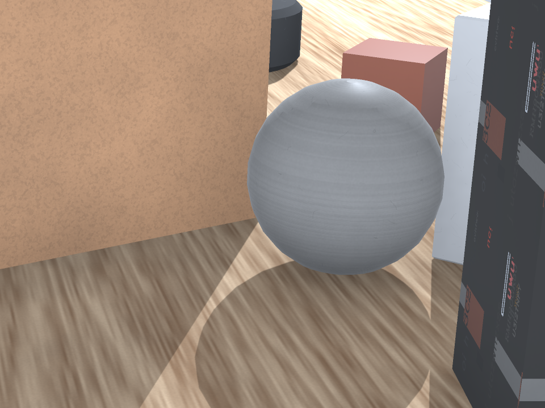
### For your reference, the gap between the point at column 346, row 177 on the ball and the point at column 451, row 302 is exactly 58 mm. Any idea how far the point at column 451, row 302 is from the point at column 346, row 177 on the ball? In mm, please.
58 mm.

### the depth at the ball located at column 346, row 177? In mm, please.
402 mm.

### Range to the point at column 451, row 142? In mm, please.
443 mm.

